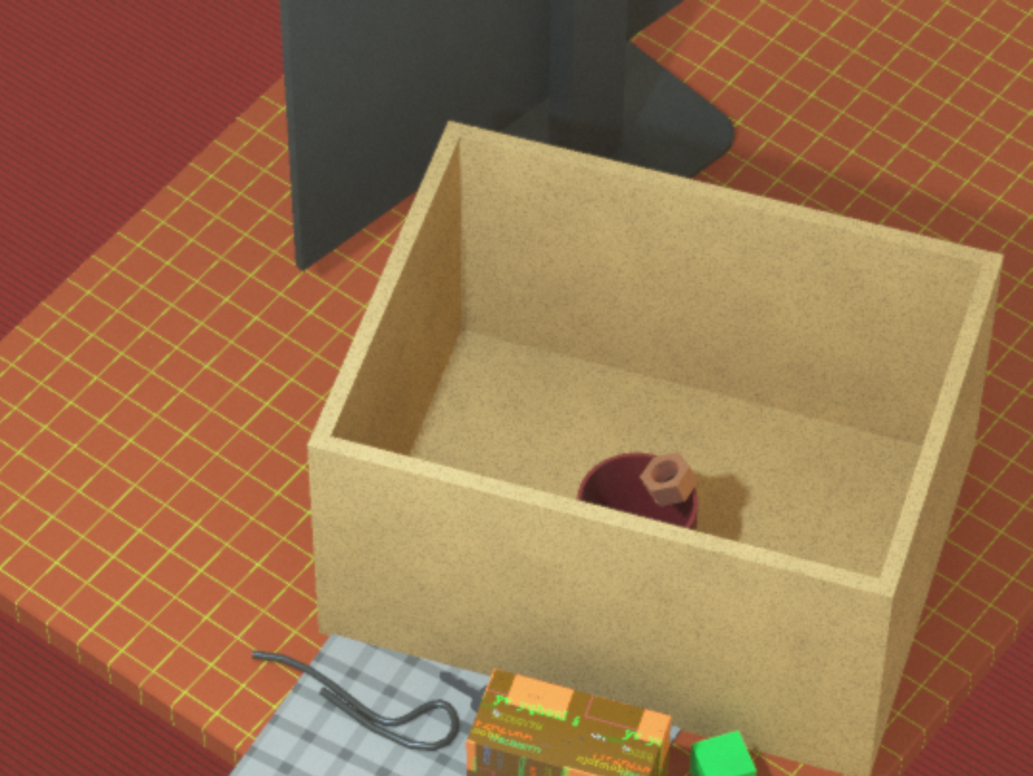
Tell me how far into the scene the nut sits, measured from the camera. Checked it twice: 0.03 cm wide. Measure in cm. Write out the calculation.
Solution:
0.03 cm can't be right, so I'll go by the picture.
True size ≈ 3.3 cm
Opposite edges: (648, 491), (689, 467)
Apparent size = √((689 − 648)² + (491 − 467)²) = 48 px
Focal length ≈ 4170 px
Distance from the camera = focal length × true size / apparent size = 4170 × 3.3 / 48 = 286.7 cm
